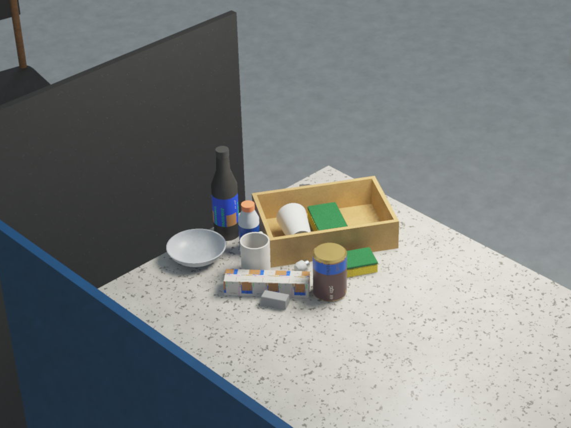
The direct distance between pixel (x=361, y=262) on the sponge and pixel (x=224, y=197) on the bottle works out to 35 cm.
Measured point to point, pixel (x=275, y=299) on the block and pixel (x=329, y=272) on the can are 13 cm apart.
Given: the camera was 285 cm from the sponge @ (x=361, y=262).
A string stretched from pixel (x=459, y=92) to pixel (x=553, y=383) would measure 306 cm.
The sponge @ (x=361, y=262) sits 285 cm from the camera.
